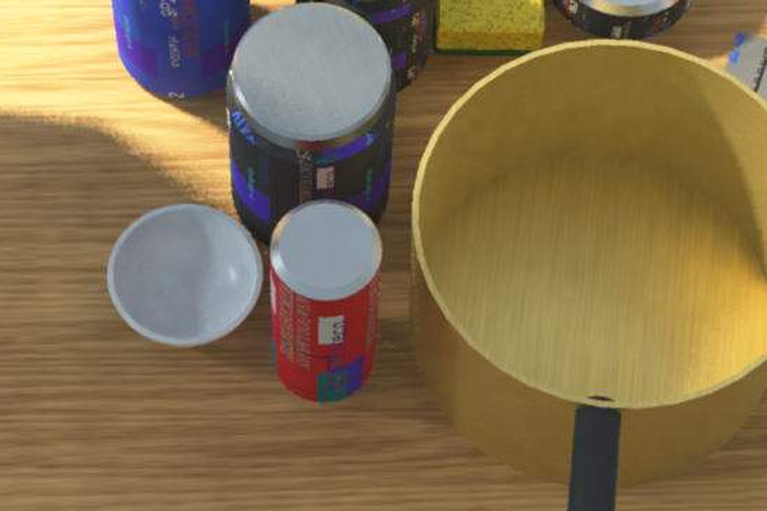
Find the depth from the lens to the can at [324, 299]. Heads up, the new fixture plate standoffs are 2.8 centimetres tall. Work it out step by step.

Real size ≈ 5.1 cm
Edges: (272, 301), (377, 301)
Apparent size = 377 - 272 = 105 px
Focal length ≈ 2510 px
Depth = focal length * real size / apparent size = 2510 * 5.1 / 105 = 121.9 cm
